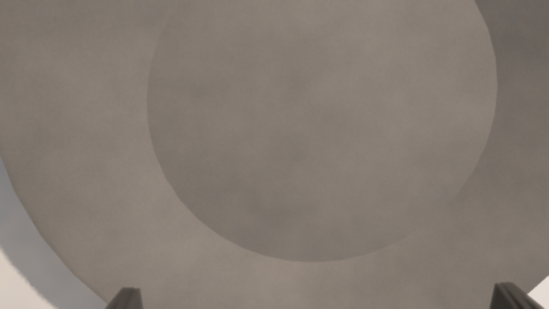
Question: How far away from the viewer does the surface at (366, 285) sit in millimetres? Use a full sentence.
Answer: The camera sees the surface at (366, 285) at a depth of 207 millimetres.

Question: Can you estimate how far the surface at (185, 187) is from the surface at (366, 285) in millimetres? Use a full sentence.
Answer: The straight-line distance between the surface at (366, 285) and the surface at (185, 187) is 100 millimetres.

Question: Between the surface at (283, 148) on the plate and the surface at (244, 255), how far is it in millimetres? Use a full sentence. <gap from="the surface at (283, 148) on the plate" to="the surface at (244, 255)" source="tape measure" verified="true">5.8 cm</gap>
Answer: Going straight from the surface at (283, 148) on the plate to the surface at (244, 255) covers 58 millimetres.

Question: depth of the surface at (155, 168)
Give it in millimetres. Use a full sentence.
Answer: The range from the camera to the surface at (155, 168) is 183 millimetres.

